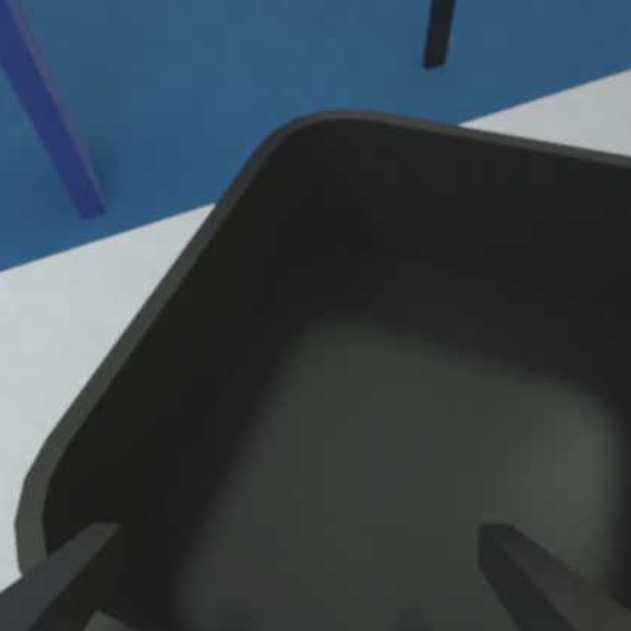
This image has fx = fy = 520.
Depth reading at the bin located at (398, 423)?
232 mm
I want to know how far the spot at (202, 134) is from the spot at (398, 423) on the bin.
1795 mm
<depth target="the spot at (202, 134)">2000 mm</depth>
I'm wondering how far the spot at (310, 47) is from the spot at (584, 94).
2187 mm
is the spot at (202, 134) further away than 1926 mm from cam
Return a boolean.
true
